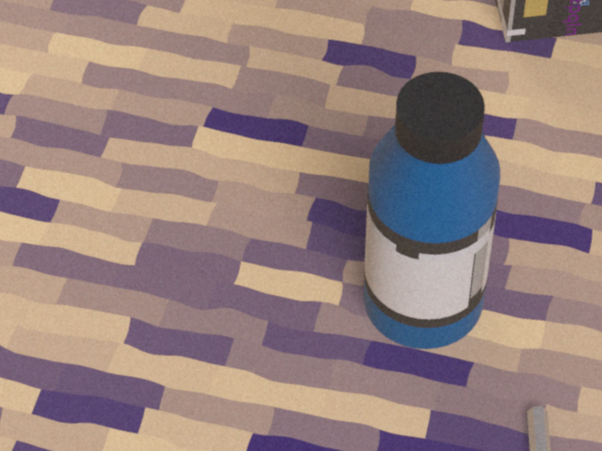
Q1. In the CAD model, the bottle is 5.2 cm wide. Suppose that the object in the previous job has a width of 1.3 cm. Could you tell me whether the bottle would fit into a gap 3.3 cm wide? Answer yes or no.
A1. No

